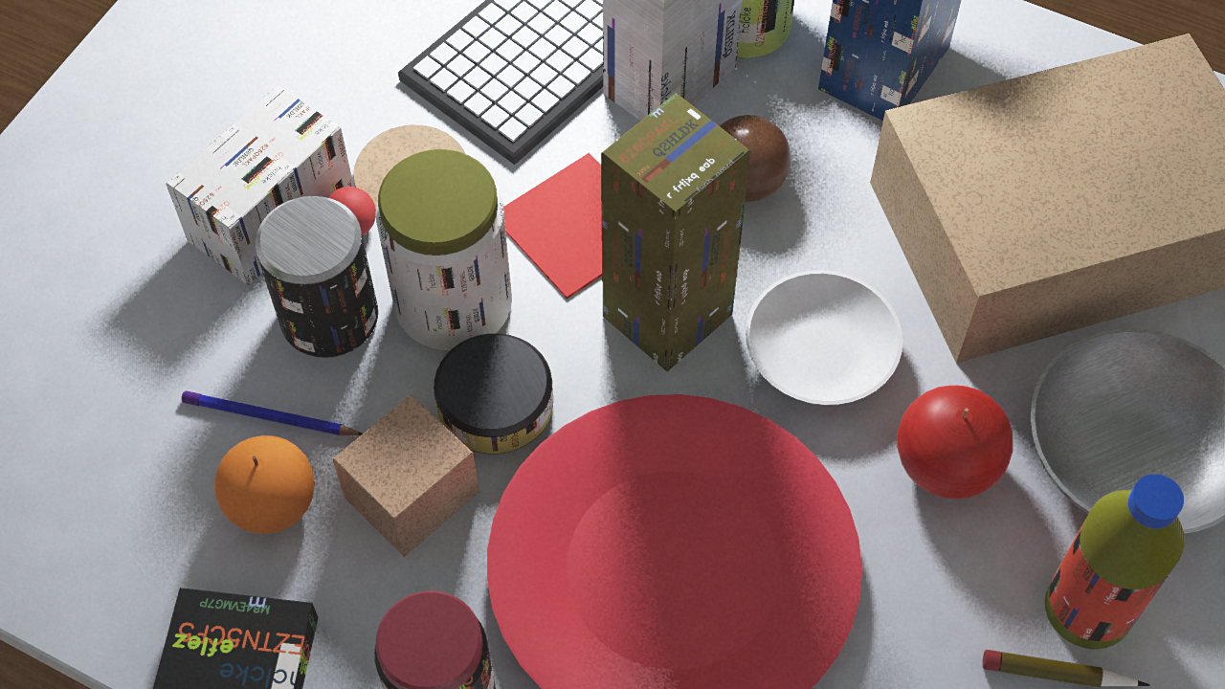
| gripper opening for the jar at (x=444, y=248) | 8.6 centimetres |
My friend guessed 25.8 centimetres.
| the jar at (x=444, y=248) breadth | 8.6 centimetres |
